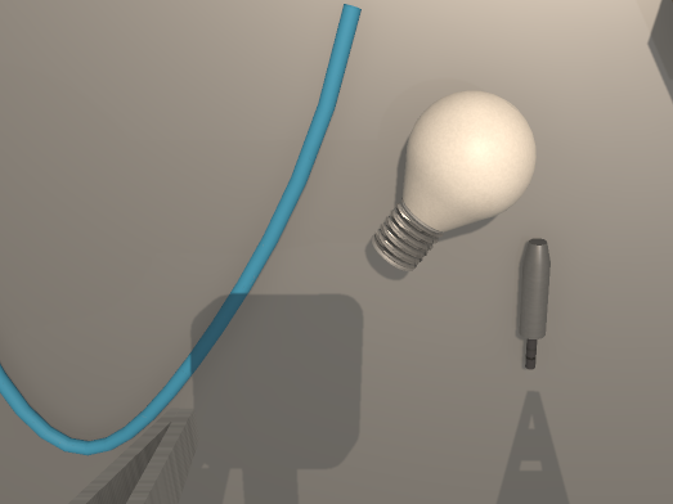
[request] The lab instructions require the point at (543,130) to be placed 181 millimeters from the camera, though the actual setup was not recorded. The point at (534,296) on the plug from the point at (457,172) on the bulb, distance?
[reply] 63 millimeters
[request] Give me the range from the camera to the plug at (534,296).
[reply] 230 millimeters
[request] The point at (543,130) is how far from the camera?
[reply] 217 millimeters
